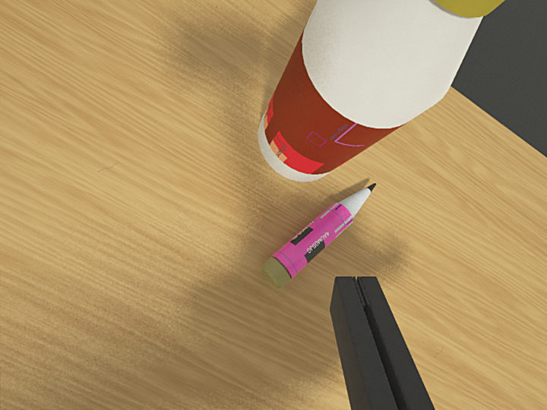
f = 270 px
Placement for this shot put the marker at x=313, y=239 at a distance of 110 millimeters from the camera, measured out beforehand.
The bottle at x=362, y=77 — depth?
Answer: 62 millimeters
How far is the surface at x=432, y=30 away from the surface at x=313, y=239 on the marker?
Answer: 75 millimeters
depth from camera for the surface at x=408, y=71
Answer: 59 millimeters
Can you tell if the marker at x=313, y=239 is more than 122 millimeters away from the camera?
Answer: no
